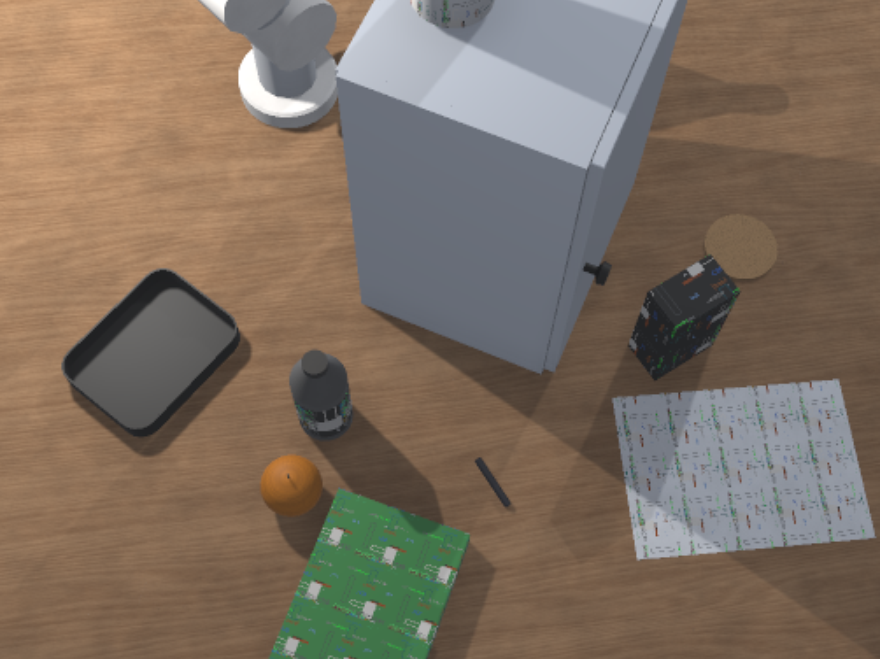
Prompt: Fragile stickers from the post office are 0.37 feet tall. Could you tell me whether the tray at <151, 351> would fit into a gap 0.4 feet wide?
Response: Nope.

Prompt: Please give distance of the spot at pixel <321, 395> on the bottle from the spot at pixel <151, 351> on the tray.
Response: About 0.9 feet.

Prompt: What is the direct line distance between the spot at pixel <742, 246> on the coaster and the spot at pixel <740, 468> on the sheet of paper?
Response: About 1 foot.

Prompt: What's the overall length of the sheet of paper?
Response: About 1 foot.

